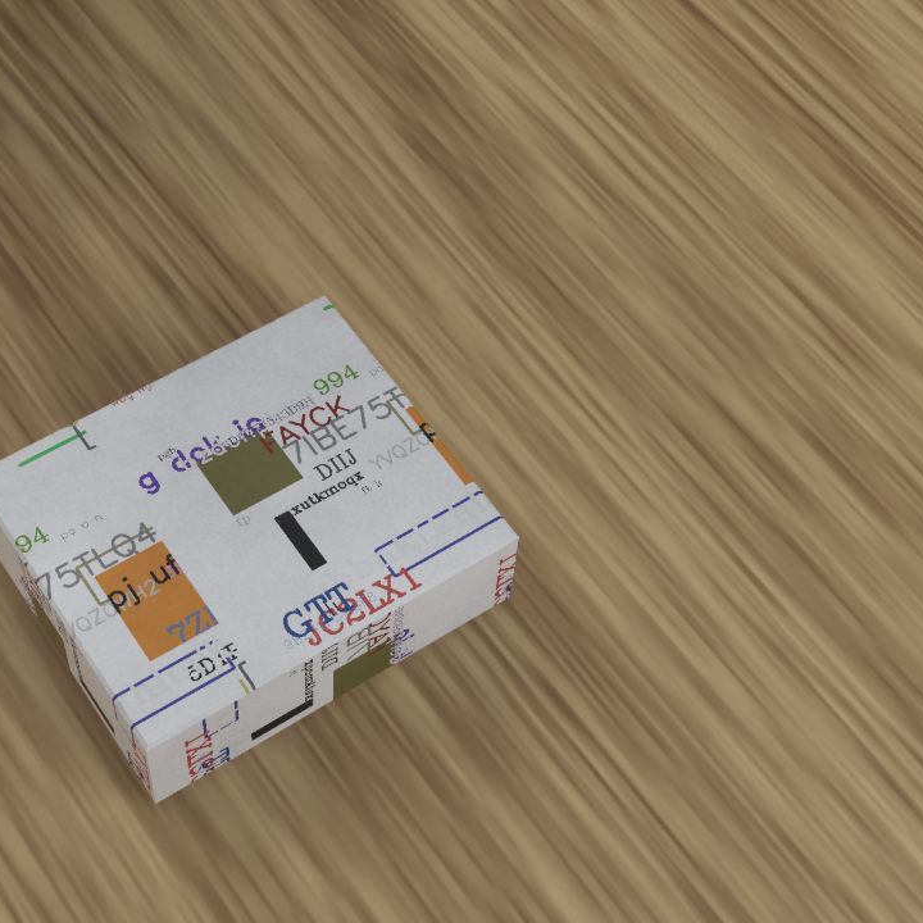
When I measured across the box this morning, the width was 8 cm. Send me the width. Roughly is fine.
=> 8 cm
